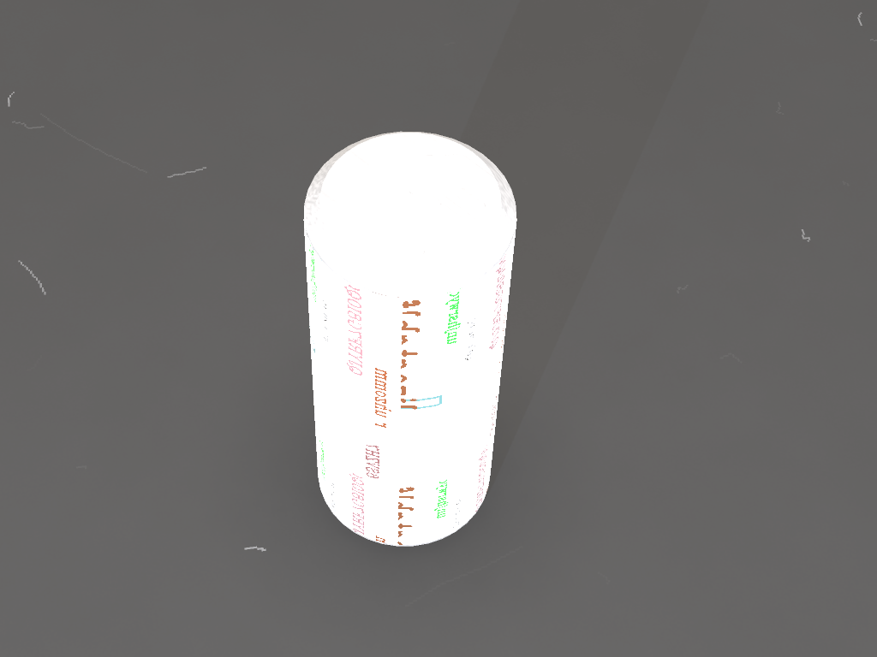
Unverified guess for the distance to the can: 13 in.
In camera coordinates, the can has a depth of 17 in.
